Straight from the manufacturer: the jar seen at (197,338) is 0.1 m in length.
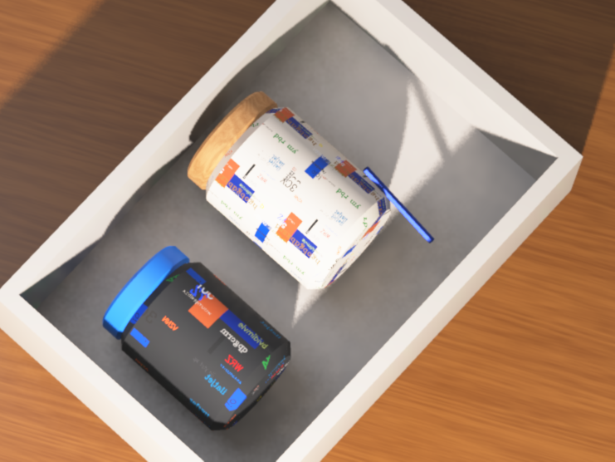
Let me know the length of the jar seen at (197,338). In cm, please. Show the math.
True span = 10.0 cm (given)
Answer: 10.0 cm
